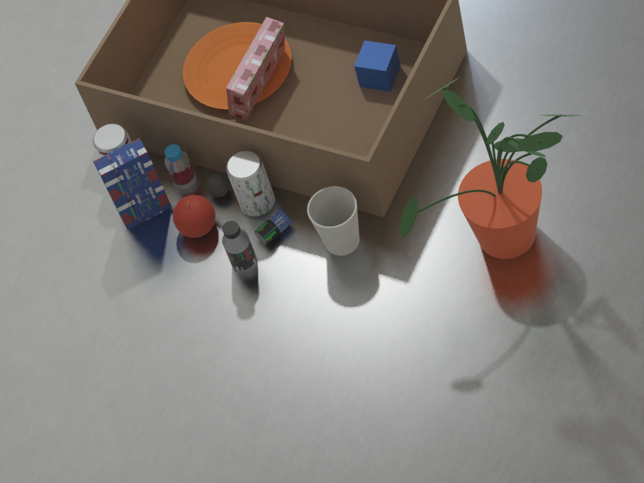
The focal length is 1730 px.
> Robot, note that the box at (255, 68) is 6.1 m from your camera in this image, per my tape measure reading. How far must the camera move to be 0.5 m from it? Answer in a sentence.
It works out to 5.6 m.
